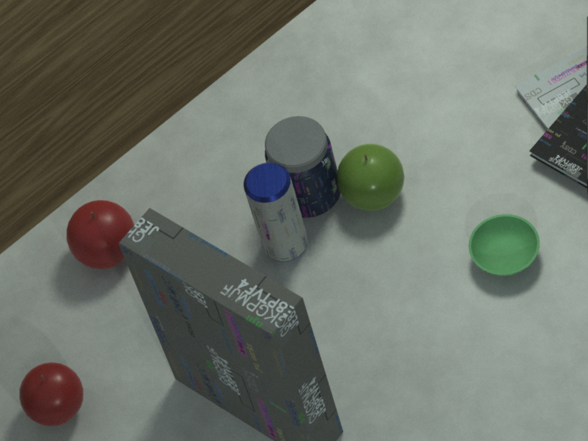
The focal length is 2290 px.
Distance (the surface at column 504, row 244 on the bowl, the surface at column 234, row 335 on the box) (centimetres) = 42
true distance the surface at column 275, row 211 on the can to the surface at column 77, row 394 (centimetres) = 30
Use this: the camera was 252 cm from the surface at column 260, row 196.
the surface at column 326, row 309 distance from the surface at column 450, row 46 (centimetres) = 39
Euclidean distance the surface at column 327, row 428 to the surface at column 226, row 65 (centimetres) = 103
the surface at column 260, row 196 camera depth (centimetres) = 252
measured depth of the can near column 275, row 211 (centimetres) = 254
